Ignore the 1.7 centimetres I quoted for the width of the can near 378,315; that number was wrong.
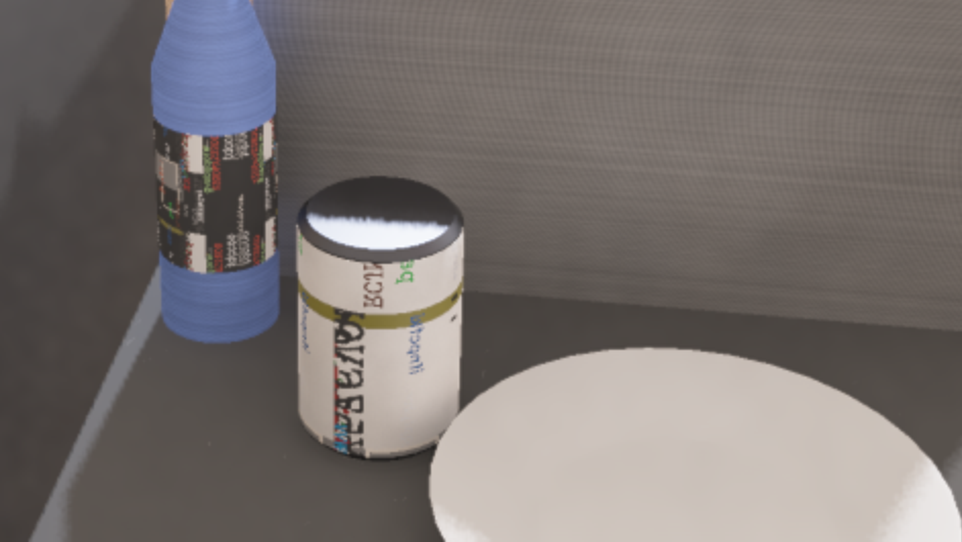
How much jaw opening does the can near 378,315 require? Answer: 7.1 centimetres
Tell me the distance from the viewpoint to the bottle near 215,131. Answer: 89.5 centimetres
